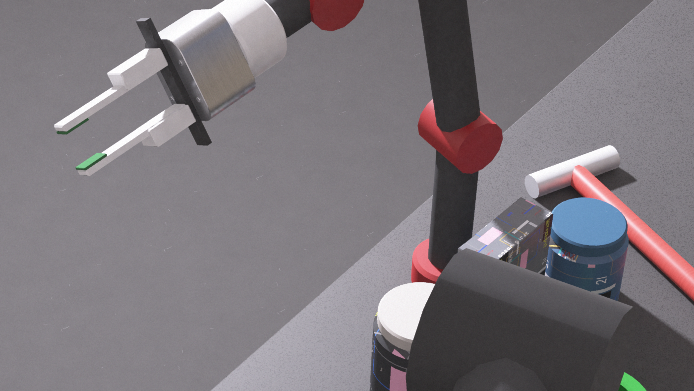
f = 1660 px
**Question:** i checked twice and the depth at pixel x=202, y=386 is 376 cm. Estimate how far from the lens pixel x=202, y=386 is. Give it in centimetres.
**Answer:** 376 cm

